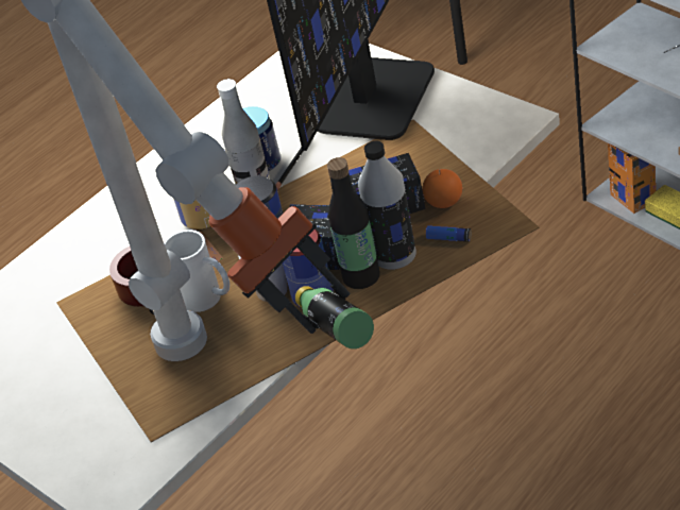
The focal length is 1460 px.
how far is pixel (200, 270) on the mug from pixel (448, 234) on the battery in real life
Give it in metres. 0.4
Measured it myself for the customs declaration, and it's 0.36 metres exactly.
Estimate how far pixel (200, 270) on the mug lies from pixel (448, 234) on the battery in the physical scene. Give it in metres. 0.36
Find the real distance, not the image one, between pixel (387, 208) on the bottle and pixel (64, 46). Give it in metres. 0.53
